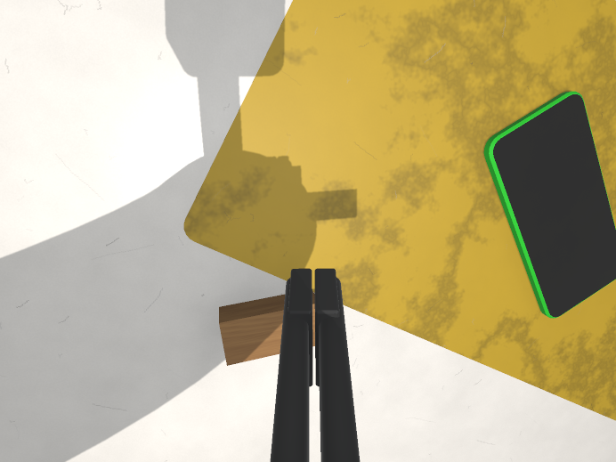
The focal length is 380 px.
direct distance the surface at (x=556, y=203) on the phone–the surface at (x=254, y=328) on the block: 9 inches.
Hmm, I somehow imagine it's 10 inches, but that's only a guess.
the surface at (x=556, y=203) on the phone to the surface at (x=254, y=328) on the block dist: 9 inches.
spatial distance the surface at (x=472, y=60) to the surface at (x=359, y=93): 3 inches.
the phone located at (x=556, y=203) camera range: 11 inches.
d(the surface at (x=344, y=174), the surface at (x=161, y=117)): 4 inches.
